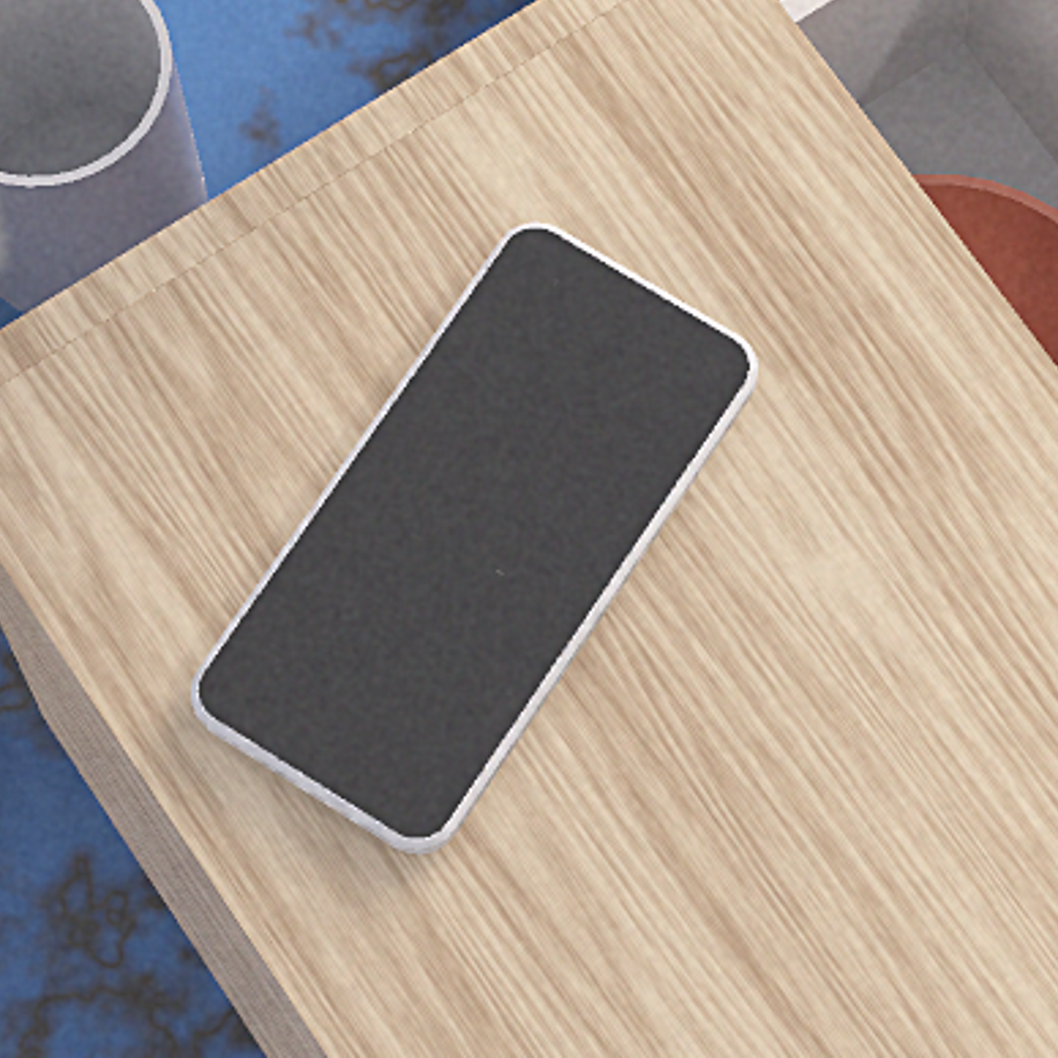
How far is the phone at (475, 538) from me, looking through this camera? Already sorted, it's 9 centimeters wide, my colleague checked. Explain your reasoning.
Real span = 9.0 cm, as given
Opposite edges: (352, 451), (598, 617)
Span in the image = √((598 − 352)² + (617 − 451)²) = 297 px
Focal length ≈ 4520 px
Depth = focal length × real span / span in the image = 4520 × 9.0 / 297 = 137.0 cm
